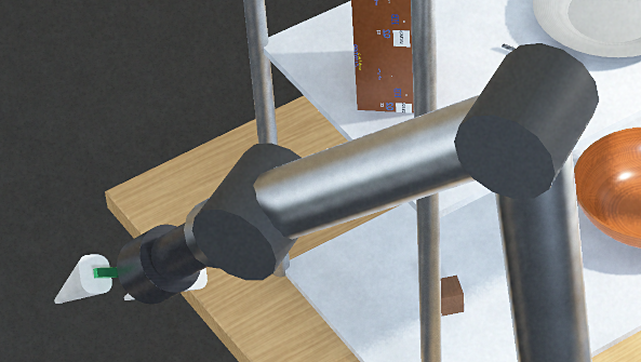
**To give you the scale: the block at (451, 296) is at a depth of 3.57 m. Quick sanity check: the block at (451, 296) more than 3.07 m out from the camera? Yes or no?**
yes

